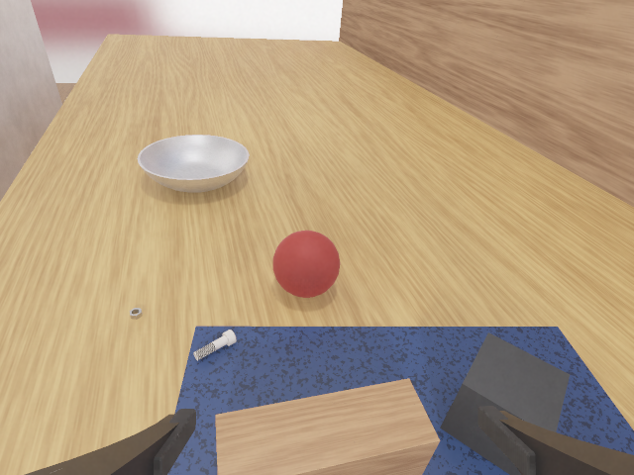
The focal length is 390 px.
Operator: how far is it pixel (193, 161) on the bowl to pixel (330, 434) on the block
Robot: approx 0.483 m
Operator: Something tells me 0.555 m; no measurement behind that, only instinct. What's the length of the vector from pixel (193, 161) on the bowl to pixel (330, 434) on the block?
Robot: About 0.483 m, straight-line.
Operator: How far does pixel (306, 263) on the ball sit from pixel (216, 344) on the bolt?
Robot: About 0.103 m, straight-line.
